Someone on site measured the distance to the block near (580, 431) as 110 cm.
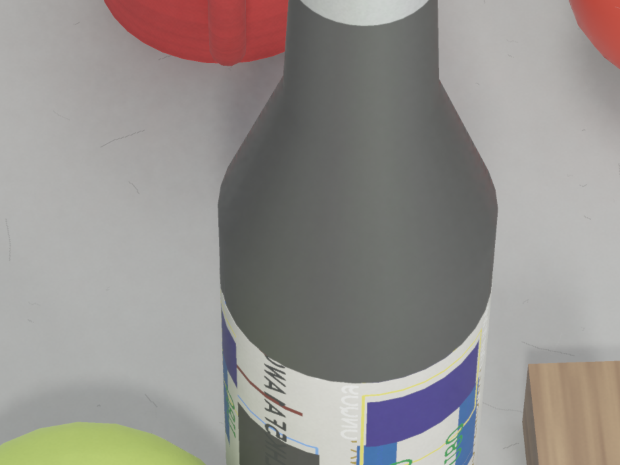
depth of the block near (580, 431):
110 cm
